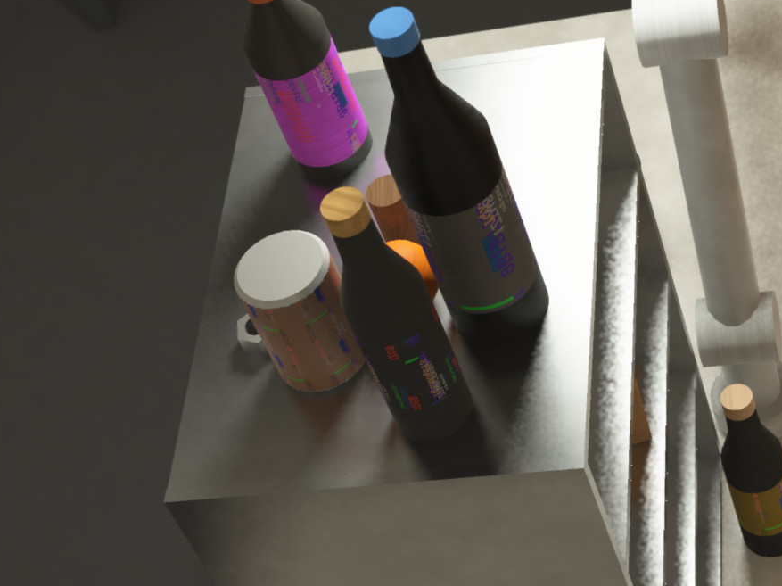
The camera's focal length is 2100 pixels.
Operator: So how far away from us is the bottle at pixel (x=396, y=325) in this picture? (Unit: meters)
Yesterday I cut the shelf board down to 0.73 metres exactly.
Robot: 1.44 metres
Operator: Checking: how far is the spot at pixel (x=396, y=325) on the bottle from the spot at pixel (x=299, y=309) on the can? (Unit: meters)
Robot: 0.11 metres
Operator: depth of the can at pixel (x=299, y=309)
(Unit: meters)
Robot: 1.52 metres
